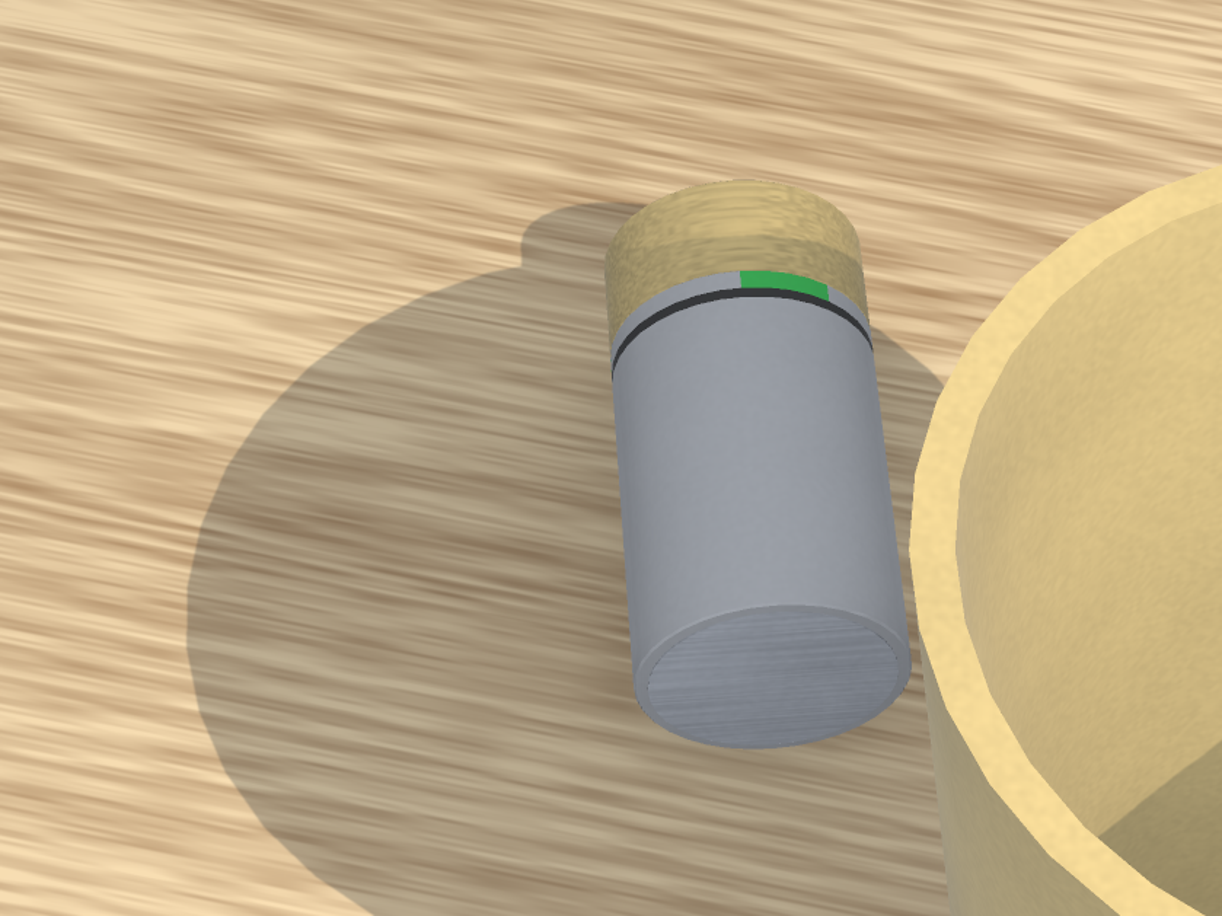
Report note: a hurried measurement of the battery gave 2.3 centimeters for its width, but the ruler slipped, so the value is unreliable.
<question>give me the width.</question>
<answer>2.5 centimeters.</answer>
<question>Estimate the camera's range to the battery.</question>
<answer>32.8 centimeters.</answer>
